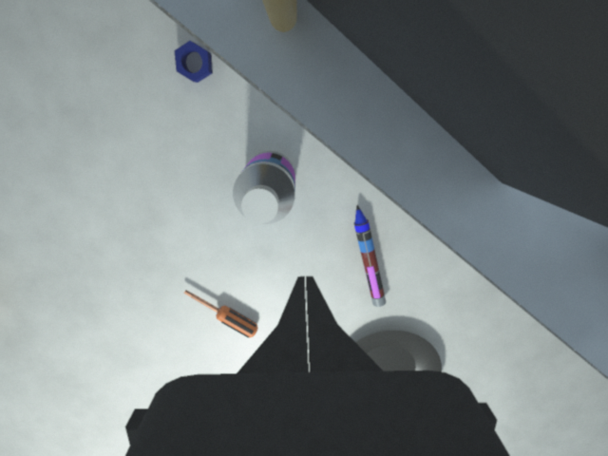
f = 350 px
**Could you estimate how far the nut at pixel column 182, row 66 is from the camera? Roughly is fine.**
34 centimetres

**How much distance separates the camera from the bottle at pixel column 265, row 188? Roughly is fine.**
28 centimetres

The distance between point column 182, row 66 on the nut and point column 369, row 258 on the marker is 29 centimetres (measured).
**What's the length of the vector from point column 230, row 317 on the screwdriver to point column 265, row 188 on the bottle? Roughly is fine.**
22 centimetres

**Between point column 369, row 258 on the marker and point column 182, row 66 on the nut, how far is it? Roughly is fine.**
29 centimetres

